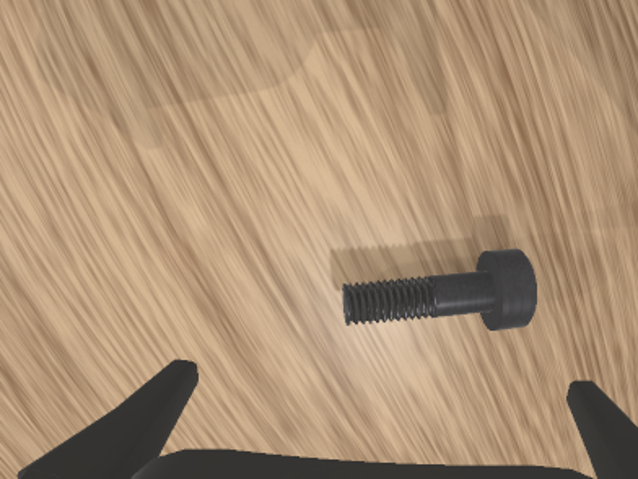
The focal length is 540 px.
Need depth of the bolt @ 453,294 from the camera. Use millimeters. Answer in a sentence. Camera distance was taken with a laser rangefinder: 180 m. About 185 millimetres, going by the photo. Is 180 m a typo?
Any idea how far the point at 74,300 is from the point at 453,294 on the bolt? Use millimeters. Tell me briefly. ~147 millimetres
